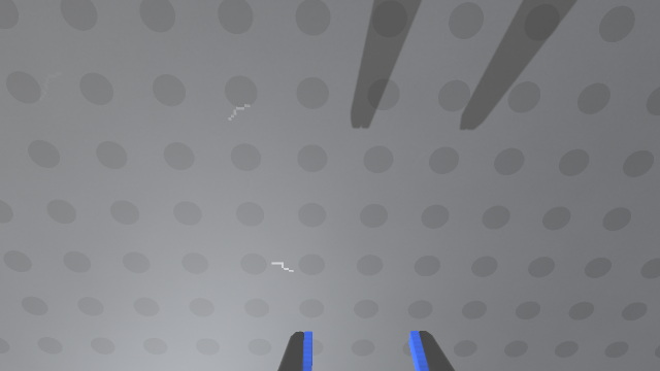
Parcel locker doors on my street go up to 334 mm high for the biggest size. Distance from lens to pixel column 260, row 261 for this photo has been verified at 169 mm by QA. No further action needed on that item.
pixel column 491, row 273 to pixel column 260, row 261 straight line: 92 mm
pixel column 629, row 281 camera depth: 176 mm
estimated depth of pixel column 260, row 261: 169 mm
